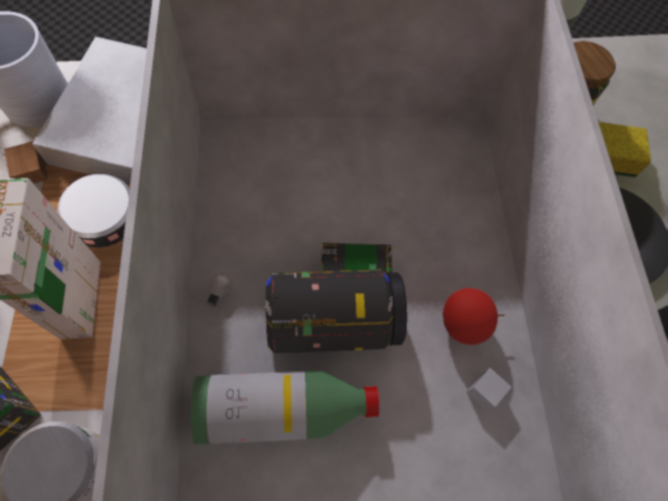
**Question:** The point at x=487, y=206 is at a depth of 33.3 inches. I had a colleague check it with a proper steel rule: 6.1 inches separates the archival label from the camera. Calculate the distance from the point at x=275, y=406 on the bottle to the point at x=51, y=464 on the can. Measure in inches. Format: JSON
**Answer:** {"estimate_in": 9.2}

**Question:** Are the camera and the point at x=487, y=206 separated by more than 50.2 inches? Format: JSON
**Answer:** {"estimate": false}

